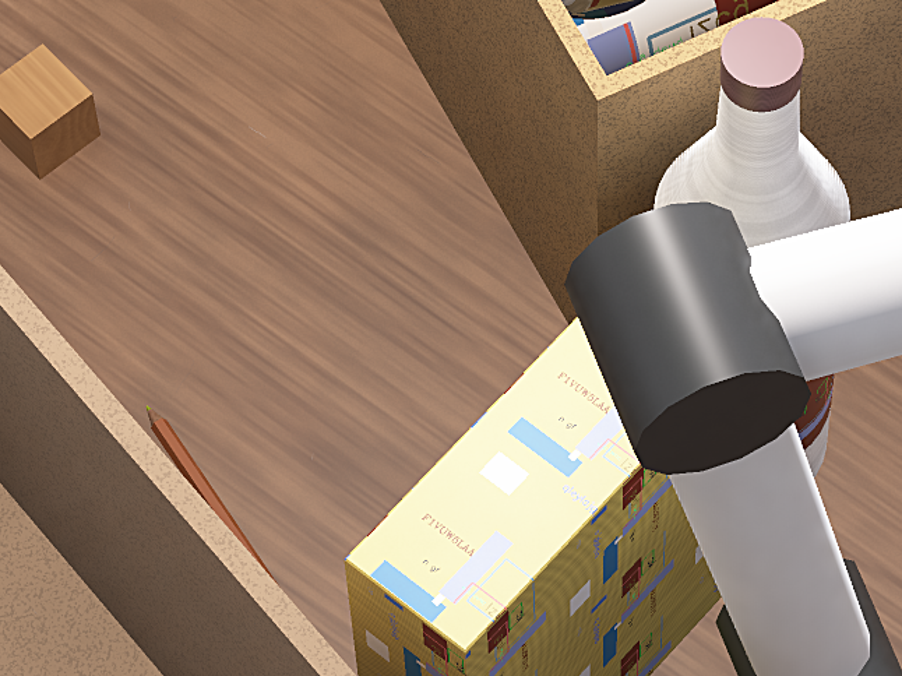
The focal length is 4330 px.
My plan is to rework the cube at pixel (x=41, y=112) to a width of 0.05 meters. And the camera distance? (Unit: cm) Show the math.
Real size ≈ 4.4 cm
Edges: (1, 141), (80, 81)
Size in the image = √((80 - 1)² + (141 - 81)²) = 99 px
Depth = focal length × real size / size in the image = 4330 × 4.4 / 99 = 192.4 cm
